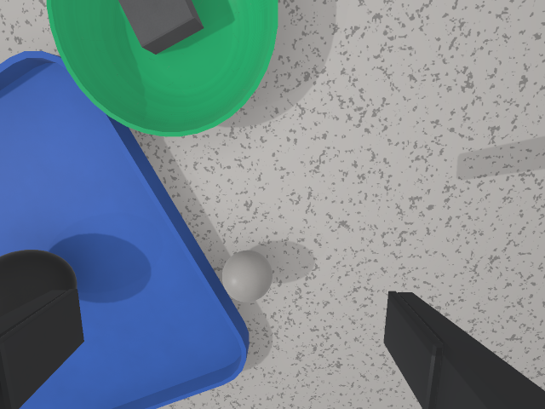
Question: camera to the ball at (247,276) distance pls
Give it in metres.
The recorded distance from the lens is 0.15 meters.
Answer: 0.15 meters.

